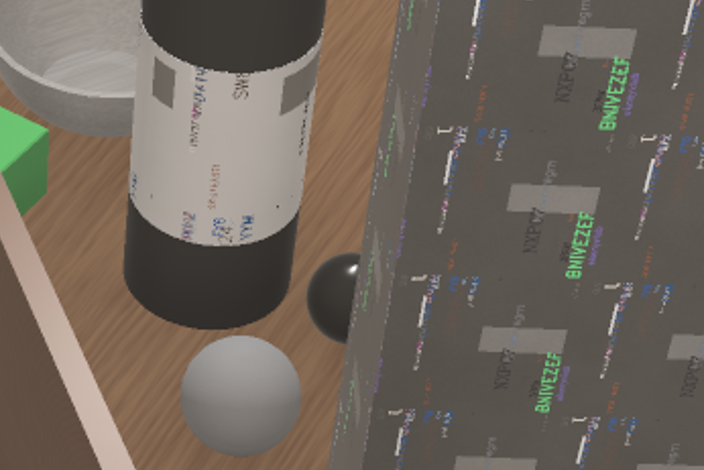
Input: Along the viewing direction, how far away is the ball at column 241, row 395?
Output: 84.7cm or so.
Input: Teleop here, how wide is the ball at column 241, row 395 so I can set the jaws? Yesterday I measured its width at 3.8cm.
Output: 3.8cm wide.
